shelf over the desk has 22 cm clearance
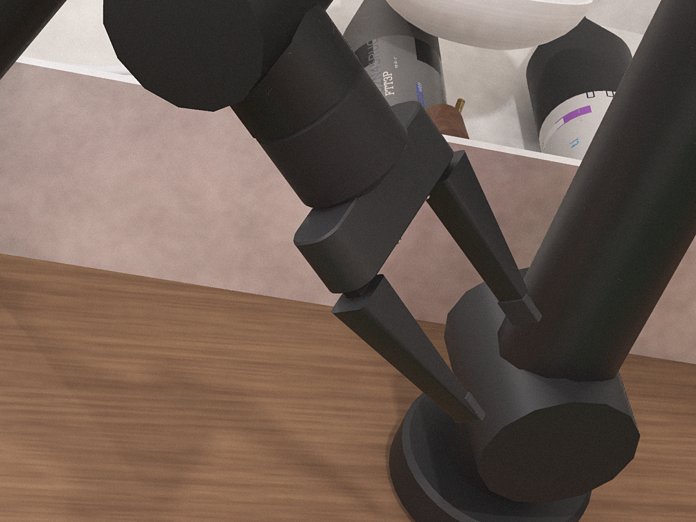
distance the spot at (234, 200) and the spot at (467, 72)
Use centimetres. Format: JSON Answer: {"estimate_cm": 38.1}
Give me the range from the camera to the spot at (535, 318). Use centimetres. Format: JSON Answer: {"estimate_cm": 108.8}
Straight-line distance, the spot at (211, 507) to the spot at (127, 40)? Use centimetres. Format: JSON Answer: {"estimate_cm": 40.3}
